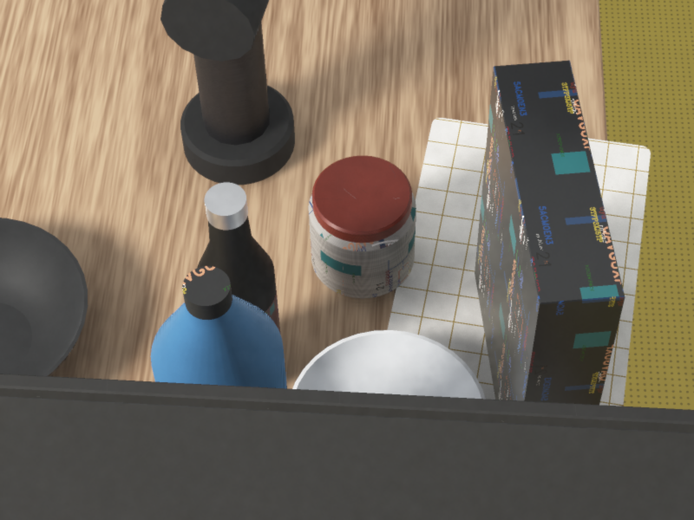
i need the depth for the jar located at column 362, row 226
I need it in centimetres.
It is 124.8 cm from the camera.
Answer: 124.8 centimeters.
